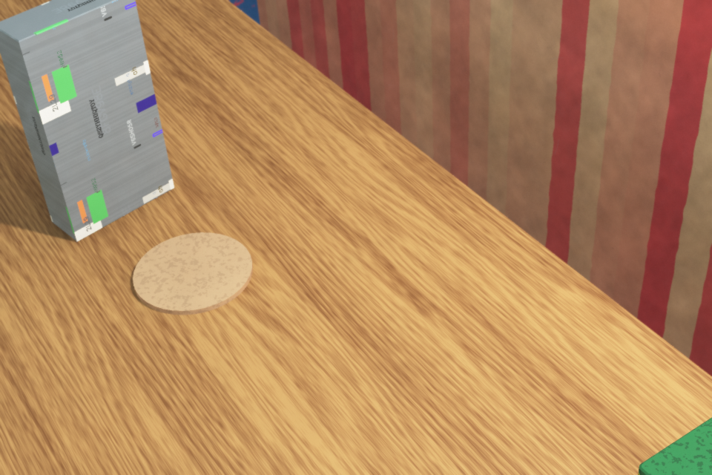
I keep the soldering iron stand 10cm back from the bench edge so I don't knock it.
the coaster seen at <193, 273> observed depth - 78cm
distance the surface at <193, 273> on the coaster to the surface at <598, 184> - 50cm
